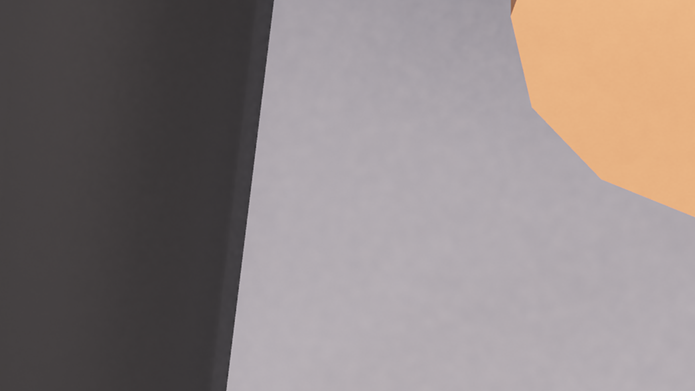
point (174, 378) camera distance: 77 centimeters
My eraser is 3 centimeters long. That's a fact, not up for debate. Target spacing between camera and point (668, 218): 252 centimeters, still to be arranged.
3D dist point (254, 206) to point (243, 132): 53 centimeters
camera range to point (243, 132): 74 centimeters
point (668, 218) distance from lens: 127 centimeters
